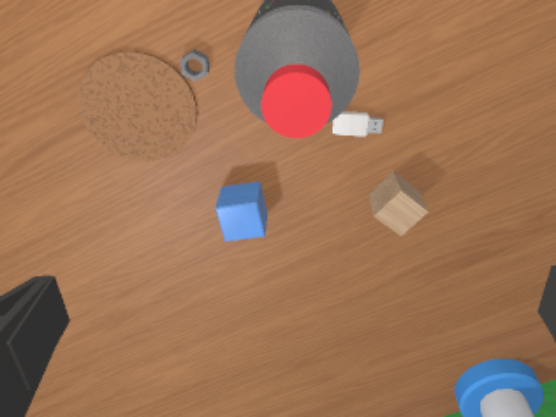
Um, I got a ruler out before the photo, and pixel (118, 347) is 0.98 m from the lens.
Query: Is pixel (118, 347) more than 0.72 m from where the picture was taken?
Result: Yep.
